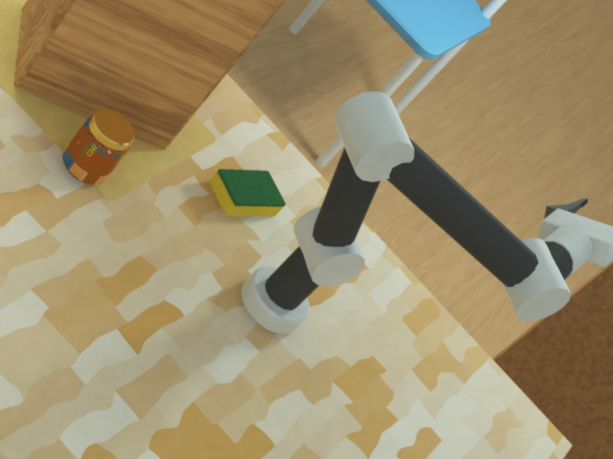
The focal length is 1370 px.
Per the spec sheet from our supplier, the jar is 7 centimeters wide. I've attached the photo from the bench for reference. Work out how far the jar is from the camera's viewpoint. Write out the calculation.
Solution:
True size = 7.0 cm (given)
Endpoints: (78, 131), (119, 162)
Size in the image = √((119 - 78)² + (162 - 131)²) = 51 px
Distance = focal length · true size / size in the image = 1370 · 7.0 / 51 = 188.0 cm
